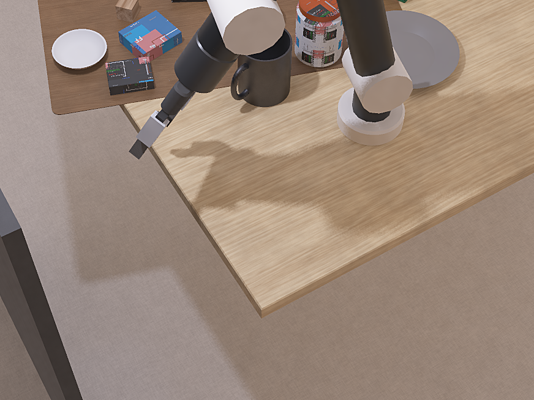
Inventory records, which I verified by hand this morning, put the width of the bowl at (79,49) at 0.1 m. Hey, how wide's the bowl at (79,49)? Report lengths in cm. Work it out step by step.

Physical size ≈ 10.0 cm (from the question)
There's nothing to calculate: the width is 10.0 cm.
